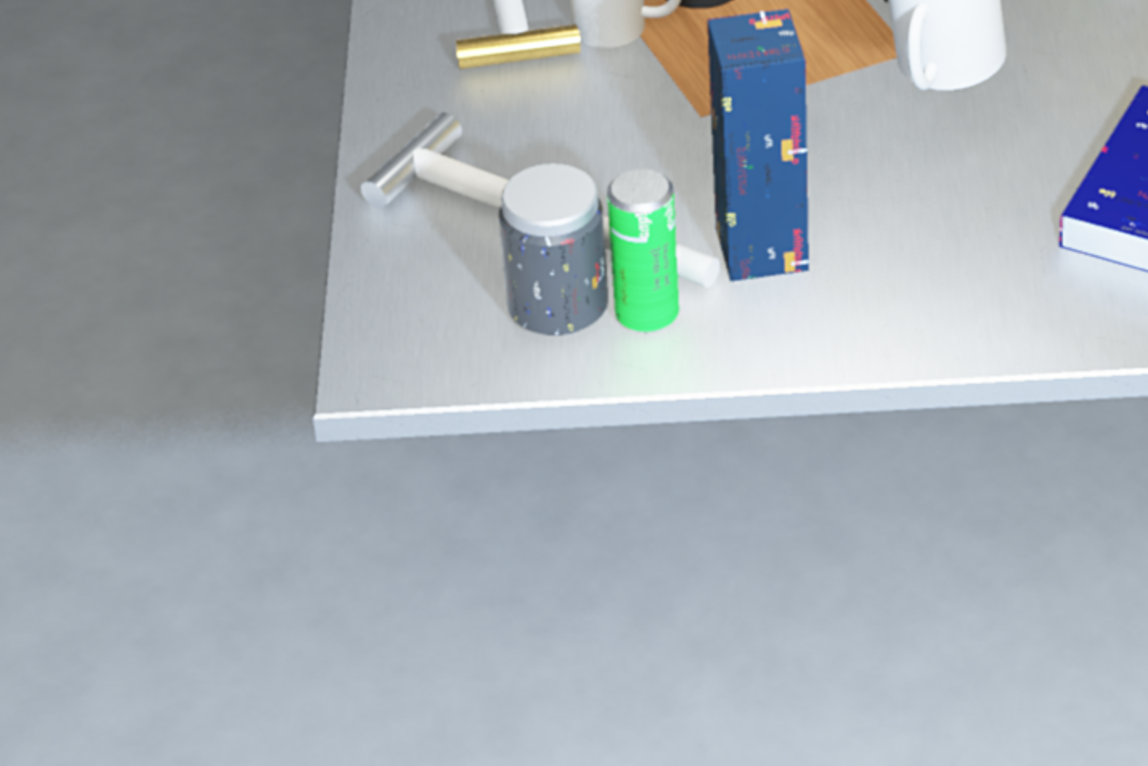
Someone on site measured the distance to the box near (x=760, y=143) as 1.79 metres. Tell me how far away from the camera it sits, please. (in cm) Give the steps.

Depth ≈ 179.0 cm (from the question)
No estimate is needed, so the answer is 179.0 cm.
